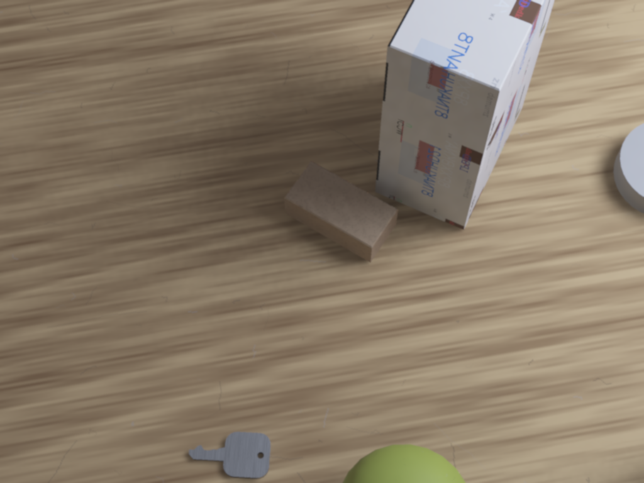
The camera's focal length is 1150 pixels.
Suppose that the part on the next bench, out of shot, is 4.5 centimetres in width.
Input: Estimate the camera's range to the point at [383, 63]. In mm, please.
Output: 804 mm
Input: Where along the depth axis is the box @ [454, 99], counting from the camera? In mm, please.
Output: 620 mm
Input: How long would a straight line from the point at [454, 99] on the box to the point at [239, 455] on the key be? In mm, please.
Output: 247 mm
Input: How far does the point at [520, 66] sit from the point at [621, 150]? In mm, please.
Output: 141 mm
